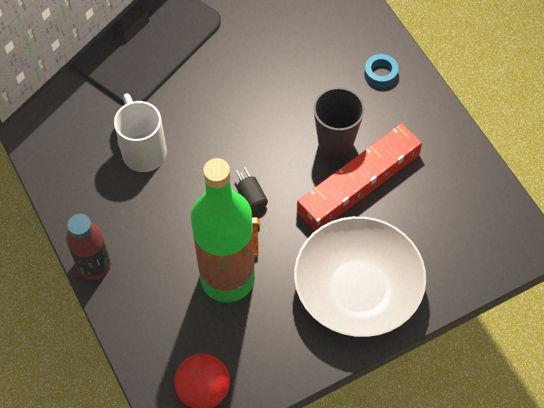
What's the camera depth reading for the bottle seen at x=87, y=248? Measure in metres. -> Maybe 1.41 m.
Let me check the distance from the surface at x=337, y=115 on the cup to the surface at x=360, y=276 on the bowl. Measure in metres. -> Roughly 0.25 m.
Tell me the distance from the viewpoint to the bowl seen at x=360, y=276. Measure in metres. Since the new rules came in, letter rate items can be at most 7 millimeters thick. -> It's about 1.49 m away.
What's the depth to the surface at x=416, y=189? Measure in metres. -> About 1.56 m.
